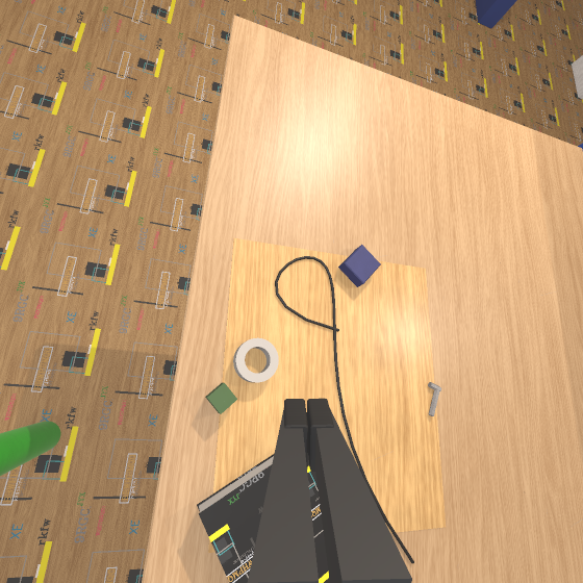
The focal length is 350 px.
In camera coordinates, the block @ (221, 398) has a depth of 39.6 cm.
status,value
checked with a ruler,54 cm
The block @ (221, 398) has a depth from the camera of 54 cm.
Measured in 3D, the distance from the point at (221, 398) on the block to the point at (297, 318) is 20 cm.
